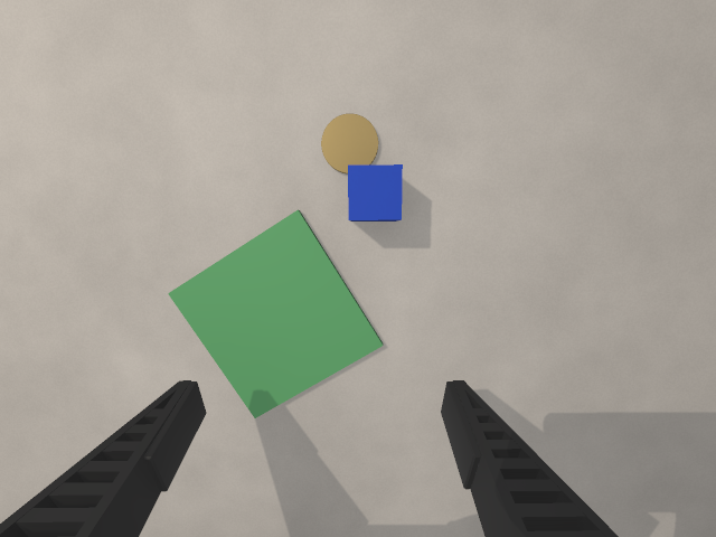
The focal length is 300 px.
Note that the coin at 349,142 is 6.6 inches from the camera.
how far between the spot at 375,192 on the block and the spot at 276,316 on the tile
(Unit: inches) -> 3.7 inches
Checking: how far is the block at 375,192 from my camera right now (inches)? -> 5.8 inches.
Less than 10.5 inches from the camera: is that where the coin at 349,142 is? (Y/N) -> Y
